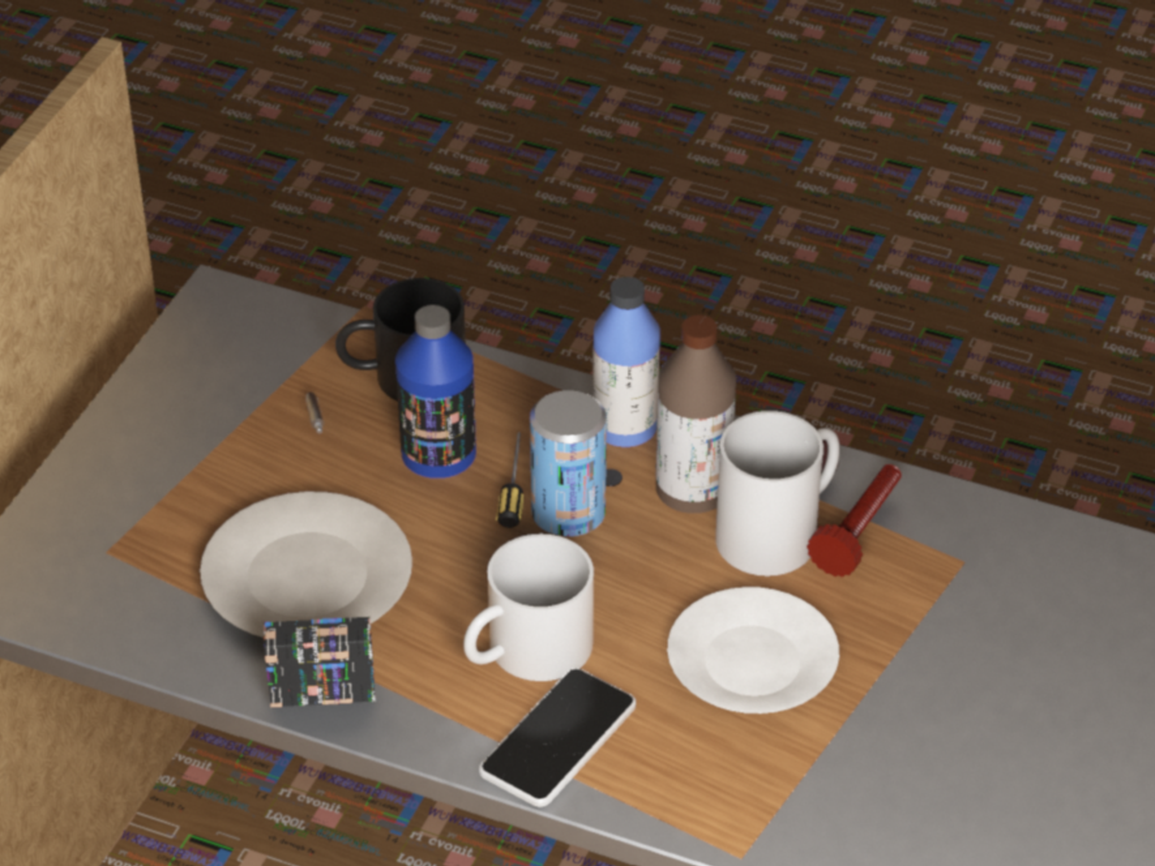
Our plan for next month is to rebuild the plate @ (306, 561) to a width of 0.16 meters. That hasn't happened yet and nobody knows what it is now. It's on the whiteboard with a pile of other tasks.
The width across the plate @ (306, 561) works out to 0.18 meters.
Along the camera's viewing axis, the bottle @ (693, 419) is 2.54 meters out.
